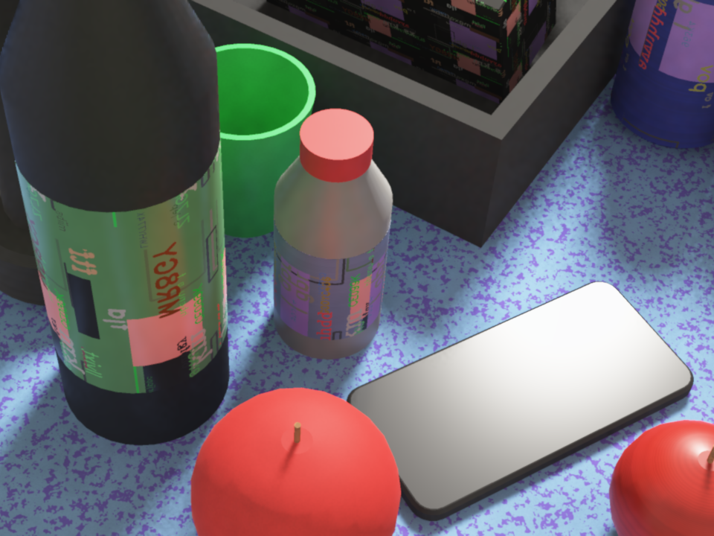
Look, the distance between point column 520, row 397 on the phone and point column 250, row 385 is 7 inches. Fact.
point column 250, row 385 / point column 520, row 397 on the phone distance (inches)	7
